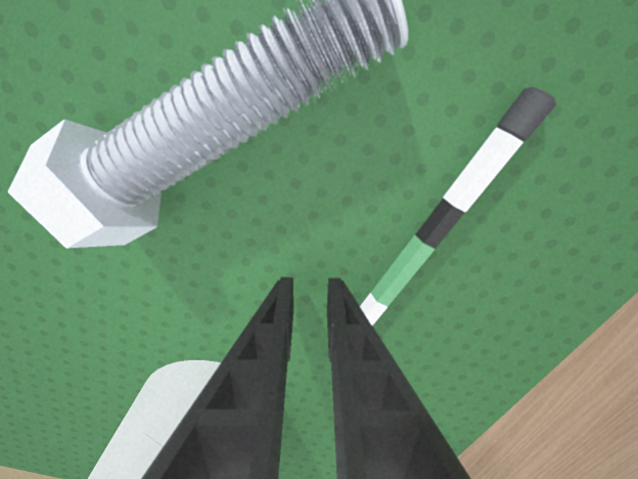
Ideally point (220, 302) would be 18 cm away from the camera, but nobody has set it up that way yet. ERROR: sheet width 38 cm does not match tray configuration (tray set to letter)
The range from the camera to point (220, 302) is 13 cm.
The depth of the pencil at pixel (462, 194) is 9 cm.
